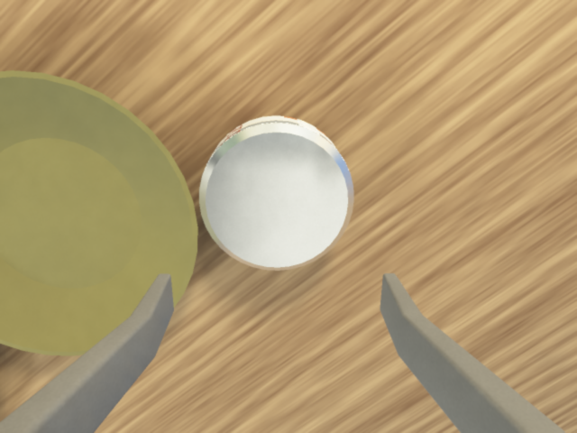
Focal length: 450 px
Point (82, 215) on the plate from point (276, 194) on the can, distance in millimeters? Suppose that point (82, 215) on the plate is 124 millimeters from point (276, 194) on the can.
124
